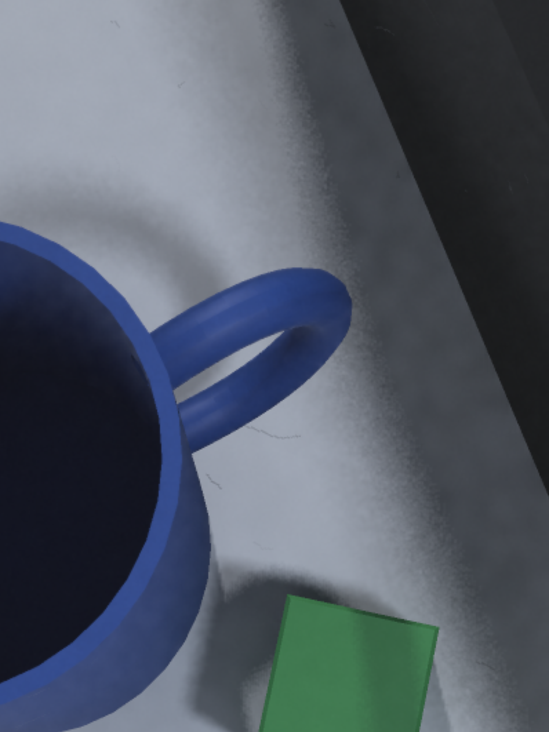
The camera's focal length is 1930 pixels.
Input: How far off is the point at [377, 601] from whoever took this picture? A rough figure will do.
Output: It's 0.39 m away.
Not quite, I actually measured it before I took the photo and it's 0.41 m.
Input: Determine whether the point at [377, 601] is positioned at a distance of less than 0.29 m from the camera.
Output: No.
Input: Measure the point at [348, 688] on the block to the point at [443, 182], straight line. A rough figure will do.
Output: It comes to 0.1 m.
